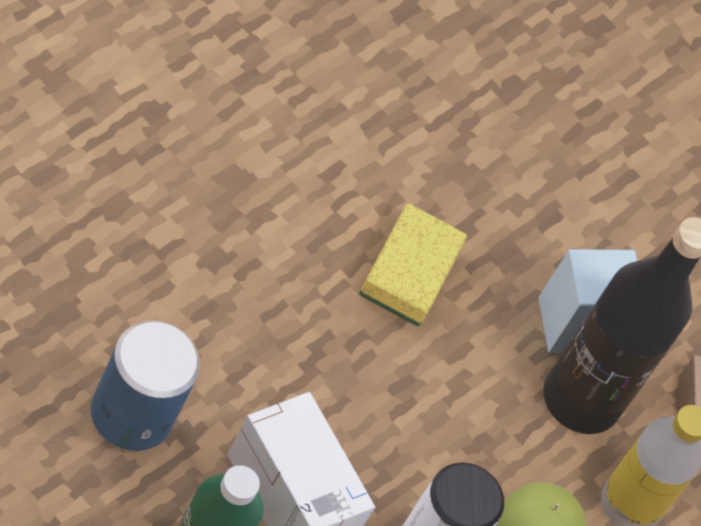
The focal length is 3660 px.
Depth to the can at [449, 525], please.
3.1 m
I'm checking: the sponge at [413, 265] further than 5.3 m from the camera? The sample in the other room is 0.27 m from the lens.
no
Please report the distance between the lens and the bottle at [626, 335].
3.2 m
